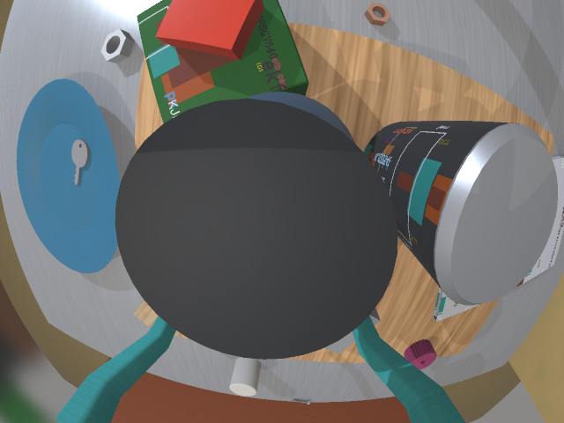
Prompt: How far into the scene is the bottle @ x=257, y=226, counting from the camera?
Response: 2.1 cm

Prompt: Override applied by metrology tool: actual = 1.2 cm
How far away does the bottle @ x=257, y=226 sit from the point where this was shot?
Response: 1.2 cm

